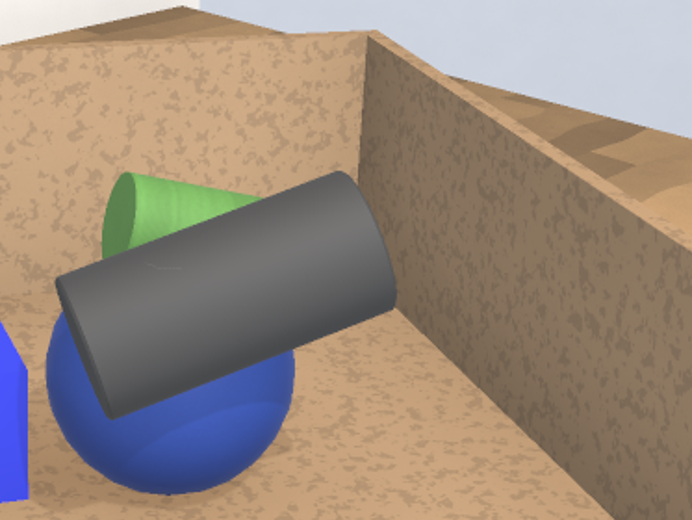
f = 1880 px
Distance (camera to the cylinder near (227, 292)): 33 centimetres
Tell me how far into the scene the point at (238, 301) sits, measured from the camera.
33 centimetres
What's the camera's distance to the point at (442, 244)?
45 centimetres
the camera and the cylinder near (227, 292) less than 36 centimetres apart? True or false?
true
